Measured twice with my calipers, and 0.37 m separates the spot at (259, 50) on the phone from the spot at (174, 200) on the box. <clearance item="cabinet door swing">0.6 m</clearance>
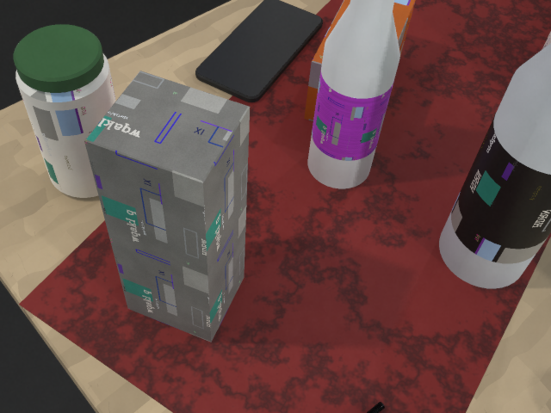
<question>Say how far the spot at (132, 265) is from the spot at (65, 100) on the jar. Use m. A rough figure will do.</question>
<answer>0.13 m.</answer>
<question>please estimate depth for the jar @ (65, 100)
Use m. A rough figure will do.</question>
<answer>0.49 m.</answer>
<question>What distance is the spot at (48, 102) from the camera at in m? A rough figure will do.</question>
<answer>0.49 m.</answer>
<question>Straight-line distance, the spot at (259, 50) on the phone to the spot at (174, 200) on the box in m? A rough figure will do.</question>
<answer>0.37 m.</answer>
